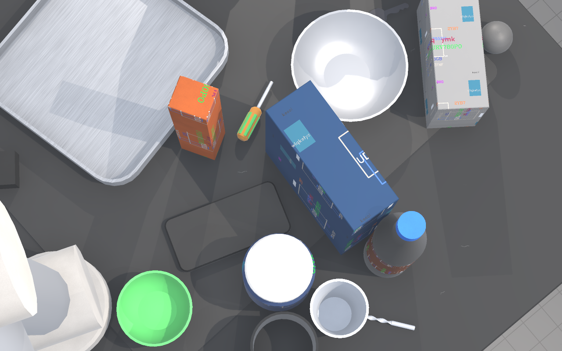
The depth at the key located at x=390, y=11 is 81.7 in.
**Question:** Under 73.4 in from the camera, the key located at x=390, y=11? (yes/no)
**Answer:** No.

